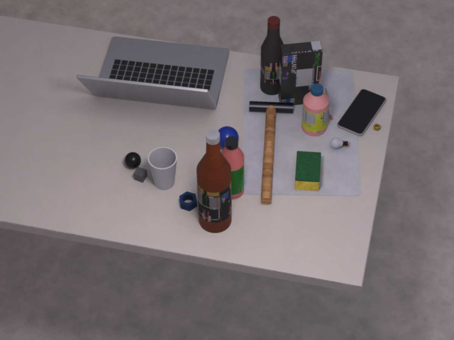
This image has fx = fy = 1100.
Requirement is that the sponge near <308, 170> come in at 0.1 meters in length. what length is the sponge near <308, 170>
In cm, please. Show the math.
Depth: about 260.9 cm
Edge pixels: (306, 189), (309, 151)
Span in the image = sqrt((309 - 306)^2 + (189 - 151)^2) = 38 px
Physical span = depth * span in the image / focal length = 260.9 * 38 / 1100 = 9.0 cm
